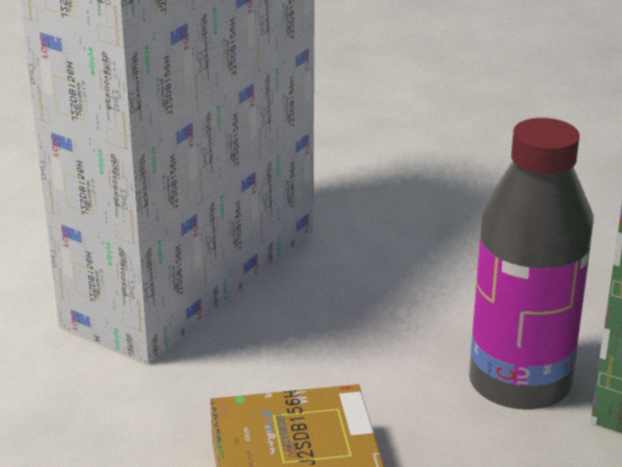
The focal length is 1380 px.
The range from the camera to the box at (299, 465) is 608 millimeters.
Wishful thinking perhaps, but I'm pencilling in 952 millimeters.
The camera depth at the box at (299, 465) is 608 millimeters.
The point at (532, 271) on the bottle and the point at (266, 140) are 179 millimeters apart.
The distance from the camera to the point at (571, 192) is 635 millimeters.
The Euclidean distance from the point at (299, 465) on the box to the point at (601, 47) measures 551 millimeters.
